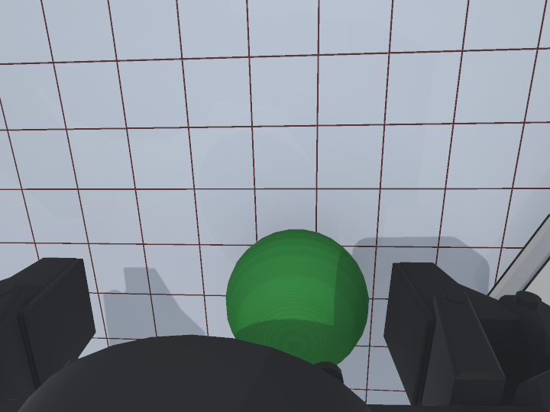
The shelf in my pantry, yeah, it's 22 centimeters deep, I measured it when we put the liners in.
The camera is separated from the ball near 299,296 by 9 centimeters.
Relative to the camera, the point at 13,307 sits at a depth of 8 centimeters.
